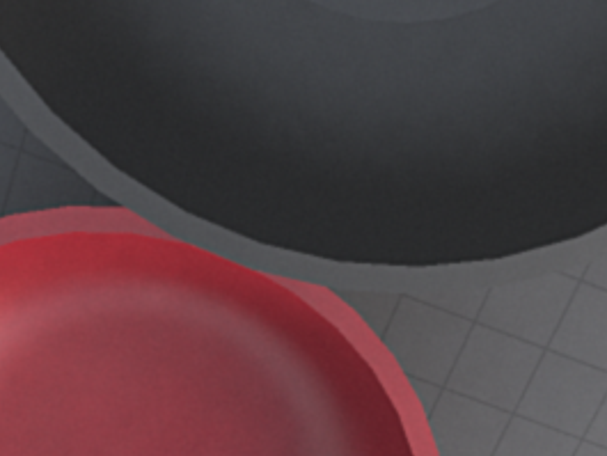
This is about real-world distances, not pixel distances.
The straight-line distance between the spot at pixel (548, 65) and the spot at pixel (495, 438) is 5.5 cm.
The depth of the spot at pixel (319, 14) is 13.5 cm.
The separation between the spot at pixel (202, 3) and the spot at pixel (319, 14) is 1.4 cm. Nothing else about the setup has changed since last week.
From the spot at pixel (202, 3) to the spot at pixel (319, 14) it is 1.4 cm.
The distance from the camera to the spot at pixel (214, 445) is 15.4 cm.
